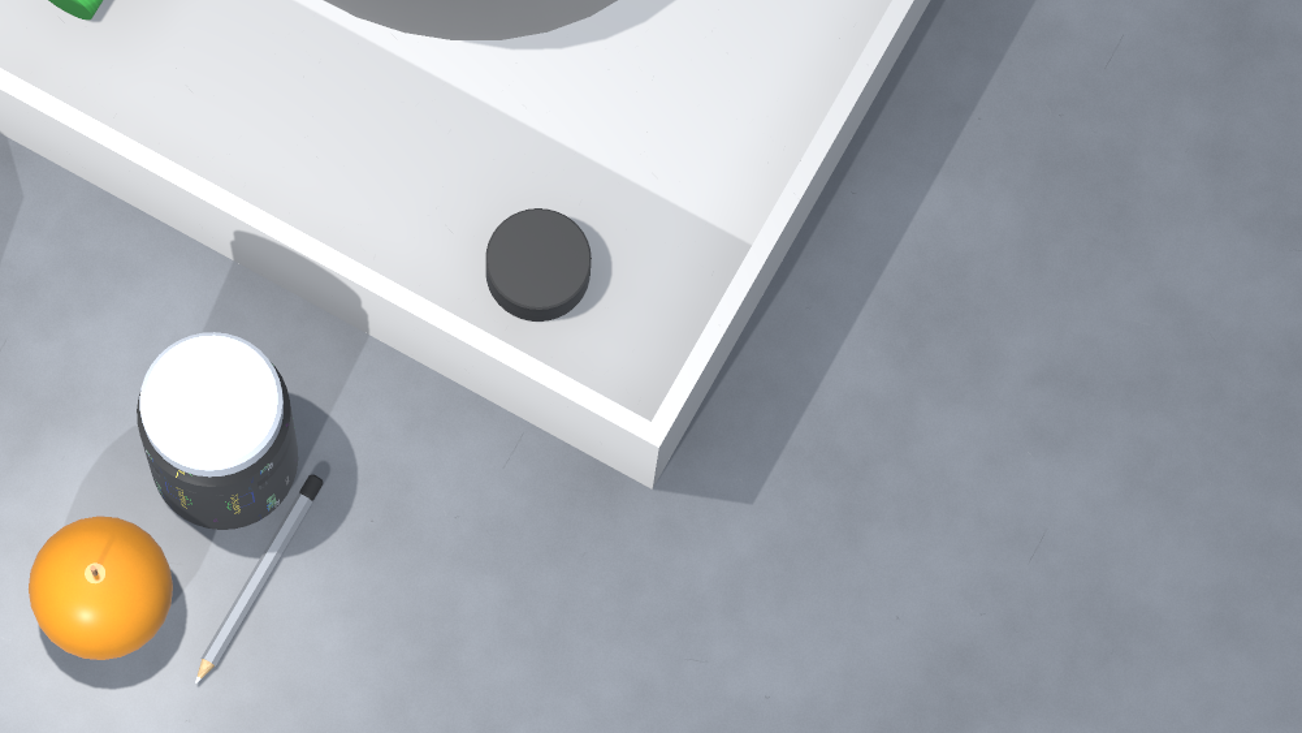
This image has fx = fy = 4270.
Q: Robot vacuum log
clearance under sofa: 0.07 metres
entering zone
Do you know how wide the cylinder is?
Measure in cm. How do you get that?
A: Depth ≈ 191.8 cm
Edges: (485, 264), (589, 264)
Size in the image = 589 − 485 = 104 px
Real size = depth × size in the image / focal length = 191.8 × 104 / 4270 = 4.7 cm
